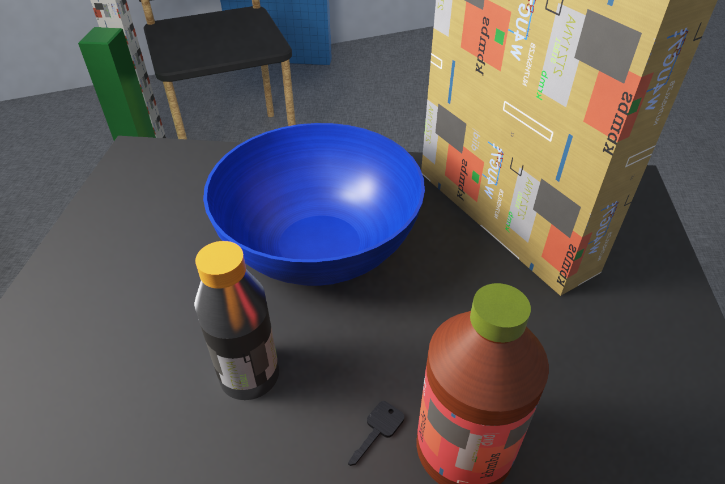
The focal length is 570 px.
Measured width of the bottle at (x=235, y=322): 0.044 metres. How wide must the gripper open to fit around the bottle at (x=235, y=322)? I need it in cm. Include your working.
Real size ≈ 4.4 cm (given)
There's nothing to calculate: the width is 4.4 cm.
